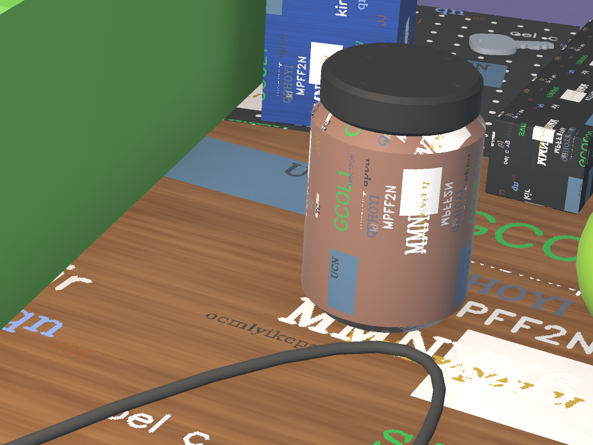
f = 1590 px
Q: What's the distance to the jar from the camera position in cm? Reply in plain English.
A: Roughly 57 cm.
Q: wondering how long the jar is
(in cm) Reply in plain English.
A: Probably 11 cm.
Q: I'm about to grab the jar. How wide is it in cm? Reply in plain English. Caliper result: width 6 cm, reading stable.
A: 6 cm wide.
